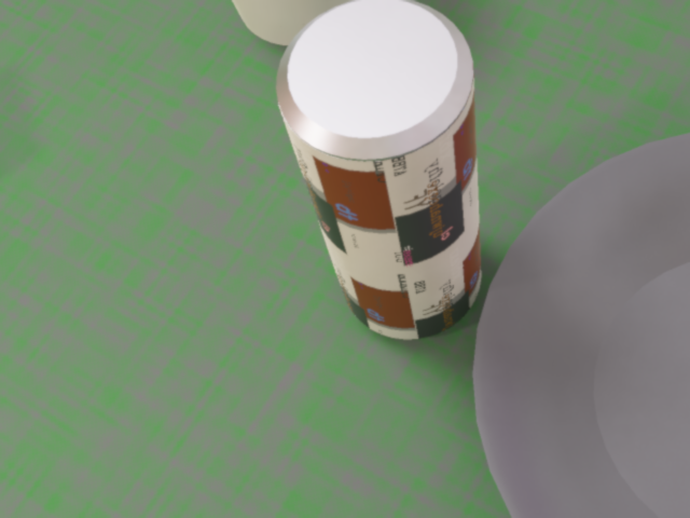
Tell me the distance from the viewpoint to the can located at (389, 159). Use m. 0.255 meters.
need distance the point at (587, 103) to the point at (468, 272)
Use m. 0.109 meters.
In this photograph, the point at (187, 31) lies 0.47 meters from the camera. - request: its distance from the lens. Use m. 0.47 meters.
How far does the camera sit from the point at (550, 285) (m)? 0.37 meters.
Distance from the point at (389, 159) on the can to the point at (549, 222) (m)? 0.127 meters.
